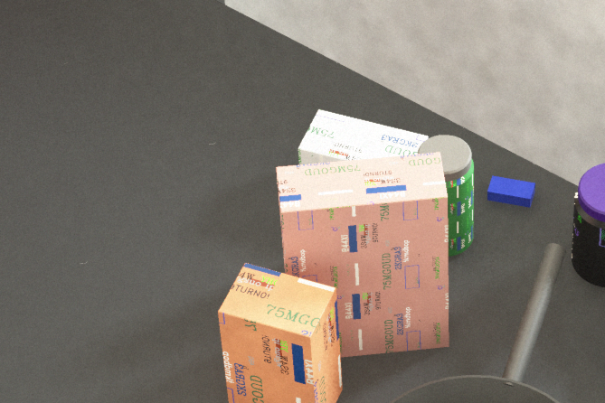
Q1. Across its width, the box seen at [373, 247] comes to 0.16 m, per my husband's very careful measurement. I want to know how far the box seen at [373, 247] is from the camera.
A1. 2.43 m

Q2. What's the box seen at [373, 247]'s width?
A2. 0.16 m

